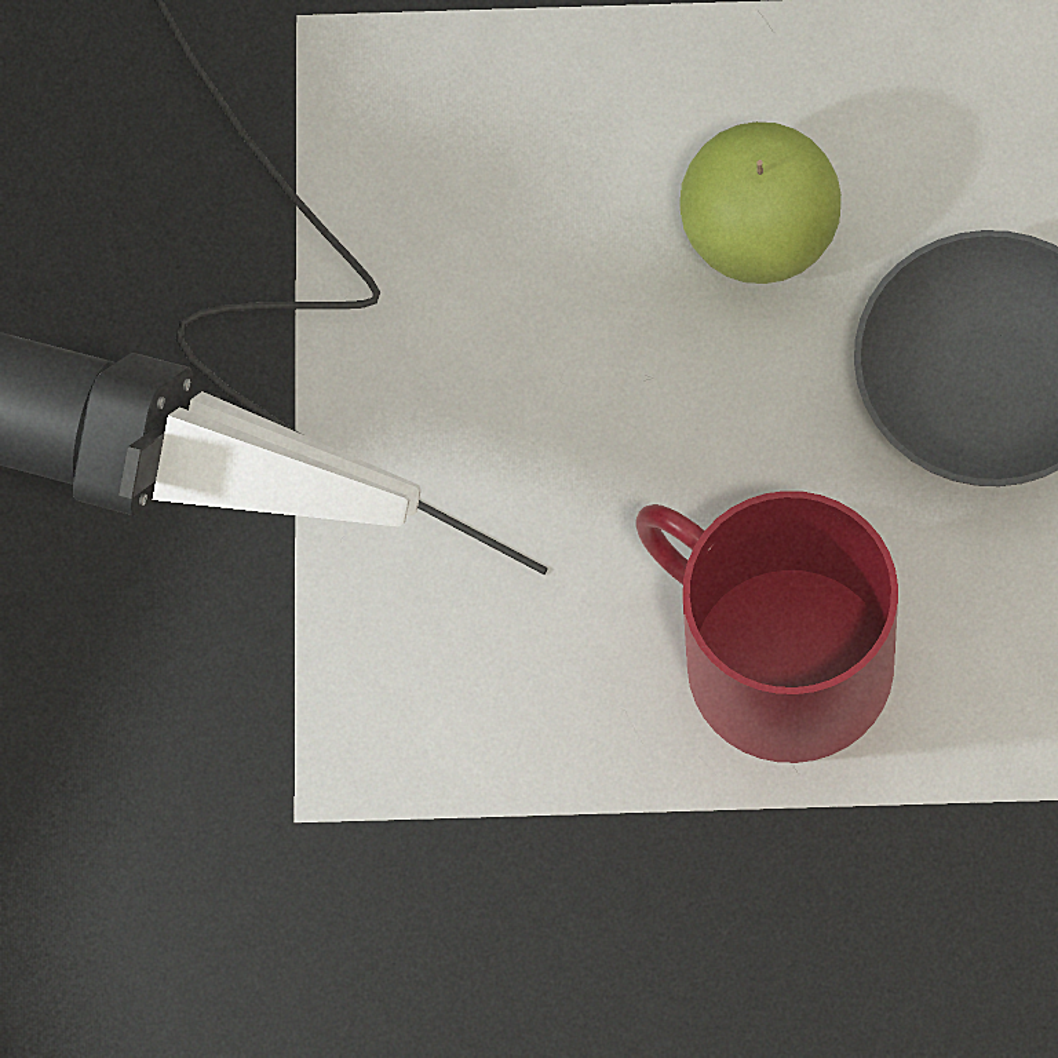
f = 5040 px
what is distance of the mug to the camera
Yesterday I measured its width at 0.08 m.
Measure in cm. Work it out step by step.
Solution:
True size ≈ 8.0 cm (your figure)
Edge pixels: (687, 648), (895, 577)
Size in pixels = √((895 - 687)² + (648 - 577)²) = 220 px
Distance = focal length · true size / size in pixels = 5040 · 8.0 / 220 = 183.3 cm
